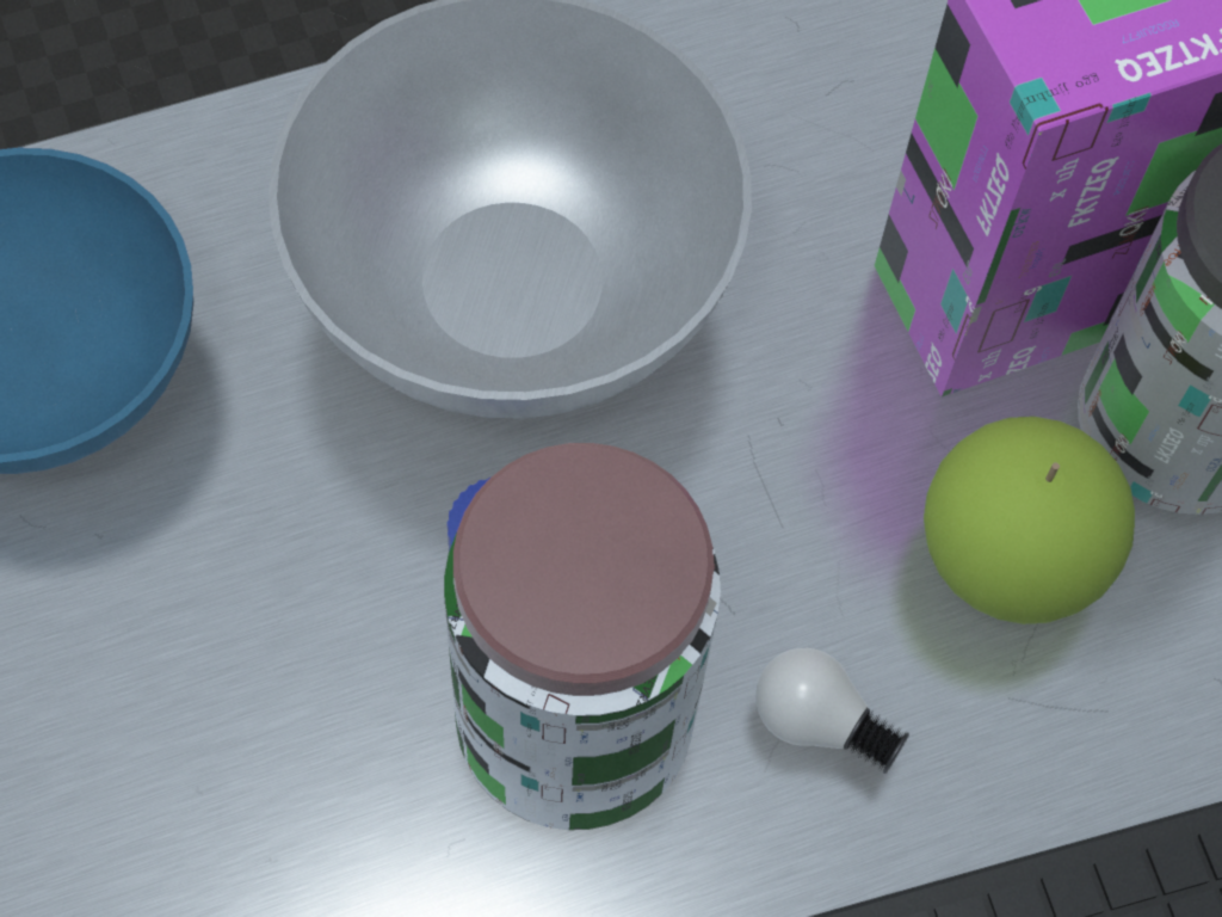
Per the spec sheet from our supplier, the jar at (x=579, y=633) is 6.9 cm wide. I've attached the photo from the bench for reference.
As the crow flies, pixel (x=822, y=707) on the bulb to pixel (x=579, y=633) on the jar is 12.7 cm.
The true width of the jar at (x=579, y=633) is 6.9 cm.
